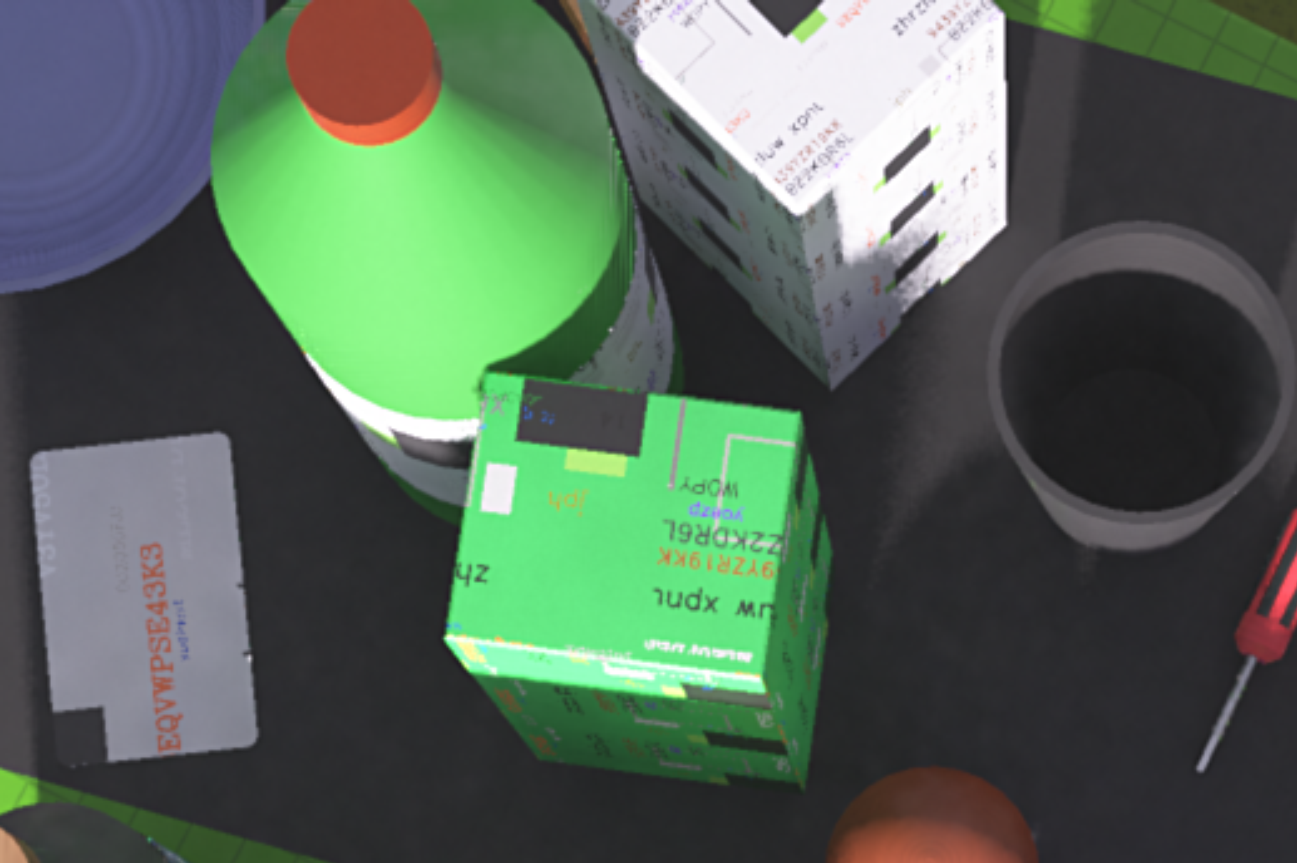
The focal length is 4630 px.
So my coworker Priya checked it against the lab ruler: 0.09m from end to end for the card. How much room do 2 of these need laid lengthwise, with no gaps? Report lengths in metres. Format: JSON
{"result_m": 0.18}

